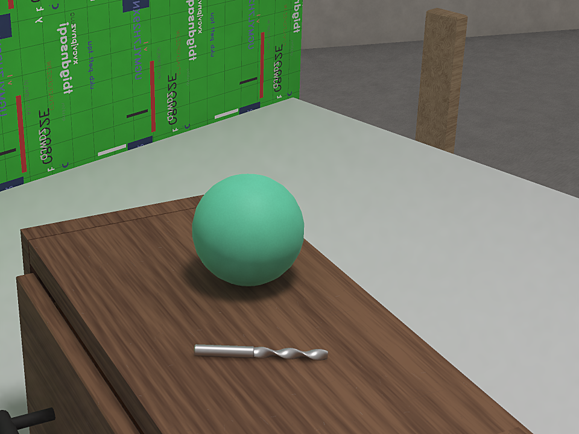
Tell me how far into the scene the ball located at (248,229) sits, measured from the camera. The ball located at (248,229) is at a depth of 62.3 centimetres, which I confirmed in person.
62.3 centimetres

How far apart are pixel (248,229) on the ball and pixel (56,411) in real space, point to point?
16.9 centimetres

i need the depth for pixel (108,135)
125 centimetres

